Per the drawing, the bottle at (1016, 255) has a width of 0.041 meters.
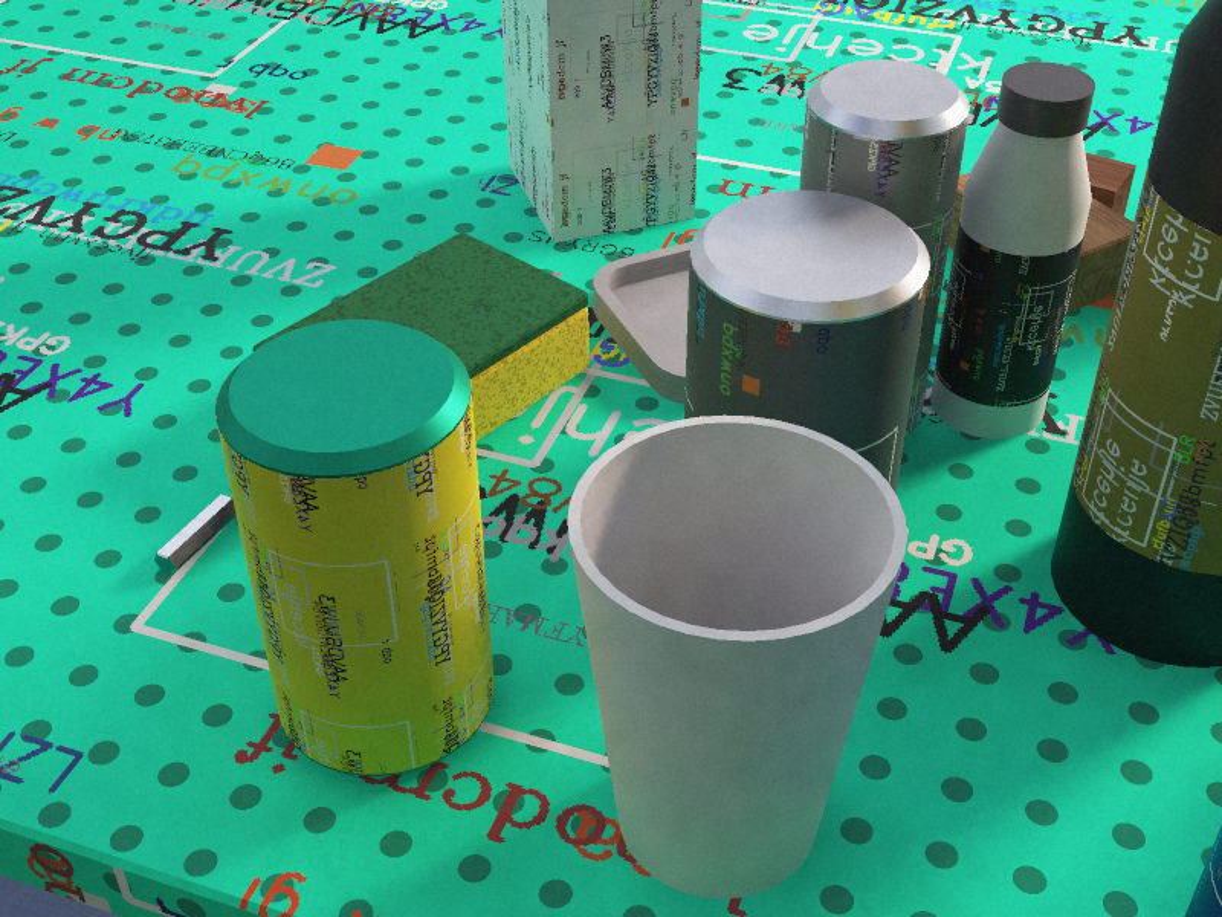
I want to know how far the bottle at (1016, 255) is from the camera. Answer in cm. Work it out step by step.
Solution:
Physical span = 4.1 cm (given)
Edge pixels: (956, 237), (1077, 262)
Apparent span = √((1077 − 956)² + (262 − 237)²) = 124 px
Focal length ≈ 1520 px
Depth = focal length × physical span / apparent span = 1520 × 4.1 / 124 = 50.3 cm
